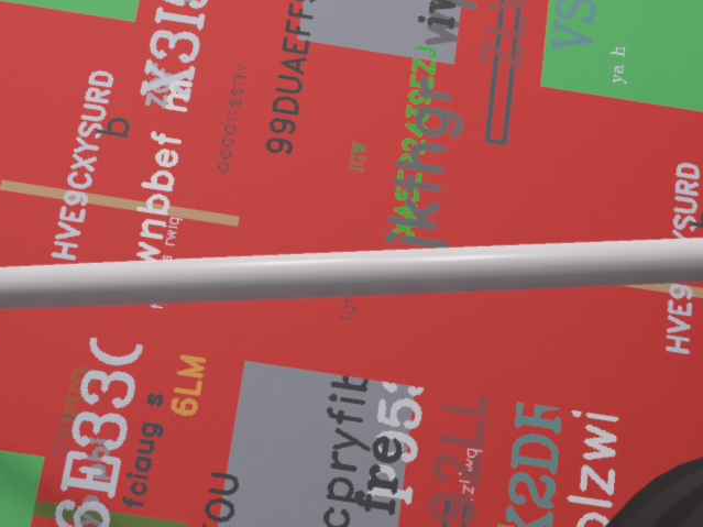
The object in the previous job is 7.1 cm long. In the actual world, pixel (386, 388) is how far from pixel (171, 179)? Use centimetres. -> 10.4 cm
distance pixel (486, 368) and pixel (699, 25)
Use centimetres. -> 16 cm
